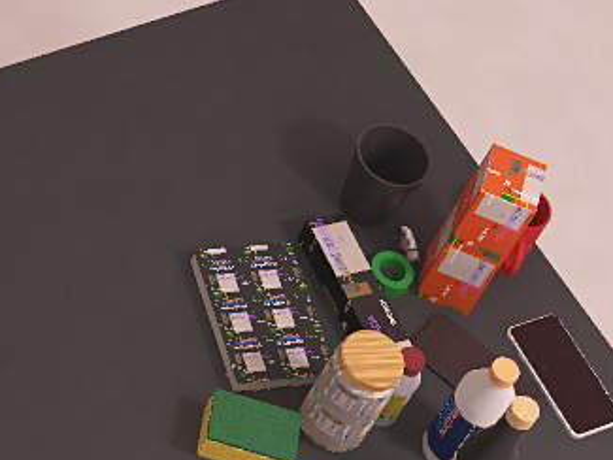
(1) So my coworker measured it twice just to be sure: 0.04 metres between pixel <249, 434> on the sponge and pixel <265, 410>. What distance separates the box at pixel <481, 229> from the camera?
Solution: approximately 3.01 metres
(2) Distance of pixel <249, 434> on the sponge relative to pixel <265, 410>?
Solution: 0.04 metres
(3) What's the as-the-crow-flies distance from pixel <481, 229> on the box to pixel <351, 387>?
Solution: approximately 0.28 metres
